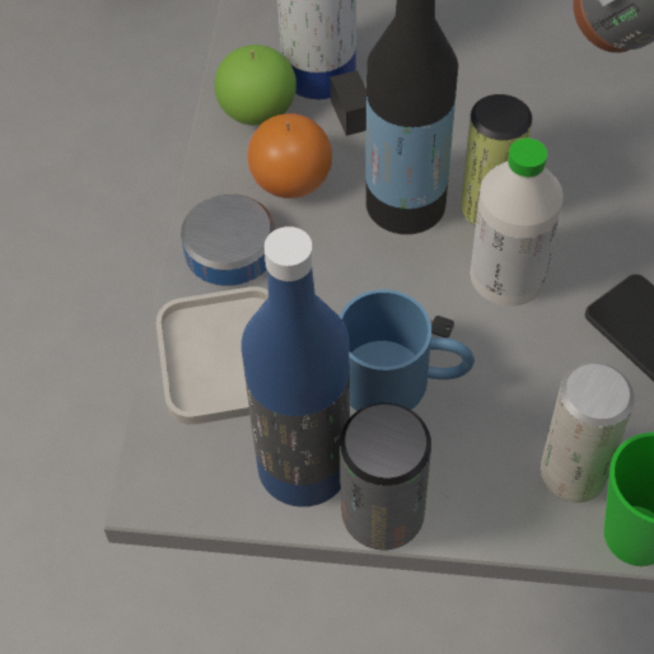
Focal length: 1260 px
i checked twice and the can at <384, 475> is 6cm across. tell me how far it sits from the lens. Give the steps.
True size ≈ 6.0 cm (from the question)
Endpoints: (341, 475), (428, 475)
Size in pixels = 428 - 341 = 87 px
Distance = focal length · true size / size in pixels = 1260 · 6.0 / 87 = 86.9 cm
